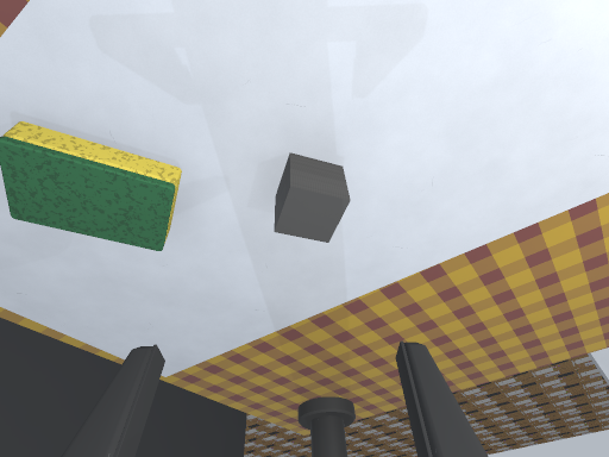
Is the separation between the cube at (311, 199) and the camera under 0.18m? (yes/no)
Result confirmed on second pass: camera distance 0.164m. Yes
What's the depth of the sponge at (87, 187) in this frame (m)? 0.166m
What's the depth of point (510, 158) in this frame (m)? 0.189m
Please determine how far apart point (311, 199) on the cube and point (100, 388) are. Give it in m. 0.417m
